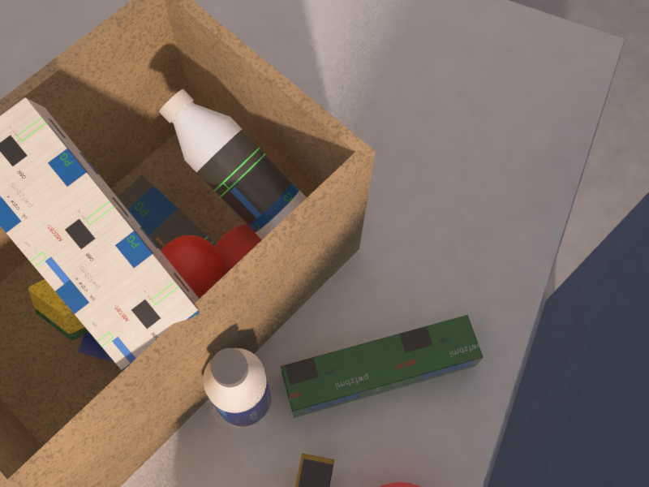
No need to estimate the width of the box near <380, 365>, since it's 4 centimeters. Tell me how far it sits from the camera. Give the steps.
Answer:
Physical size ≈ 4.0 cm (from the question)
Edges: (375, 340), (389, 390)
Size in pixels = √((389 - 375)² + (390 - 340)²) = 52 px
Focal length ≈ 760 px
Distance from the camera = focal length · physical size / size in pixels = 760 · 4.0 / 52 = 58.5 cm
